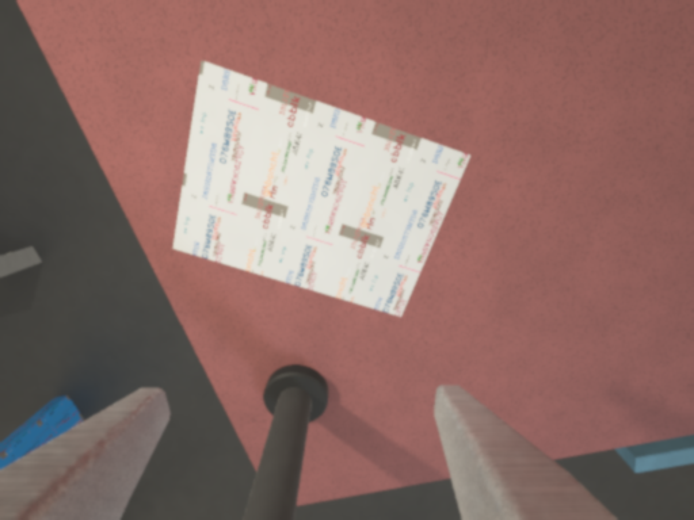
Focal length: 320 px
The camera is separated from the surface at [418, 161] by 14 in.
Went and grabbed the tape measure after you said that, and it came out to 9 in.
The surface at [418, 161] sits 9 in from the camera.
